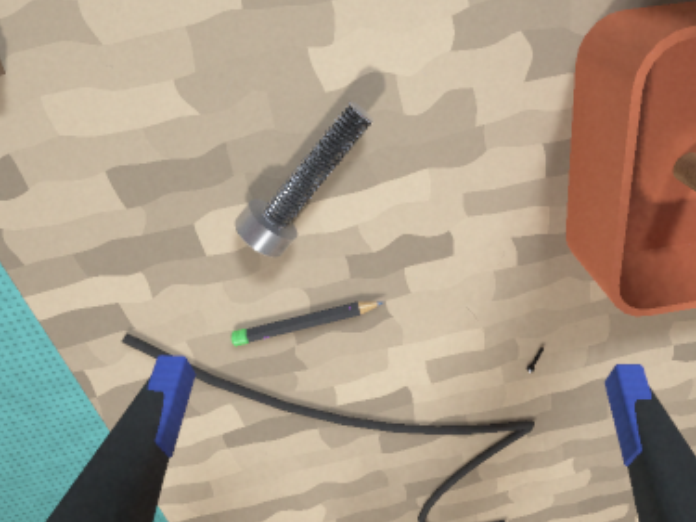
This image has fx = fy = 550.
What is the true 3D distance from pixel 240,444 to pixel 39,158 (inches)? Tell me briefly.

Straight line: 8.8 in.

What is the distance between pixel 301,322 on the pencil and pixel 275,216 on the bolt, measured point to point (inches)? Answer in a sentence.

My estimate is 3.1 in.

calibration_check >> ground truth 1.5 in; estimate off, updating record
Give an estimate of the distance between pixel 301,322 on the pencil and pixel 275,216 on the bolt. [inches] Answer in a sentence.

I'll go with the given 1.5 in.

